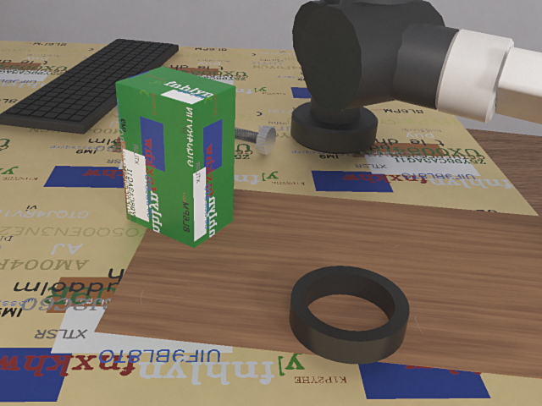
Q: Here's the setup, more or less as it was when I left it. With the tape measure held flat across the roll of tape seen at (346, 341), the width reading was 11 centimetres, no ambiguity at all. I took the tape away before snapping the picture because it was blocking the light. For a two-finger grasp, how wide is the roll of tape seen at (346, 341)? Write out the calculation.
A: Real size ≈ 11.0 cm (your figure)
No estimate is needed, so the answer is 11.0 cm.
